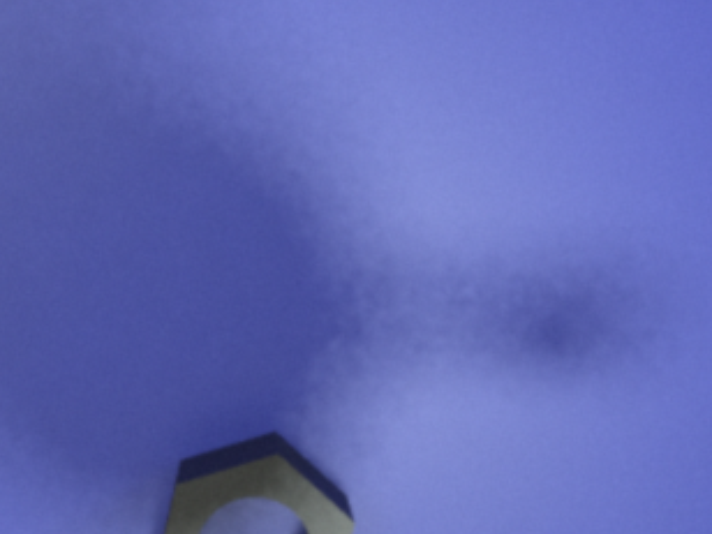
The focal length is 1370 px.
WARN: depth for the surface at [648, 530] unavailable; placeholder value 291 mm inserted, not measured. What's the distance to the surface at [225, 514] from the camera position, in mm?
204
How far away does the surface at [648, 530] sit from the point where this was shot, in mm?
210
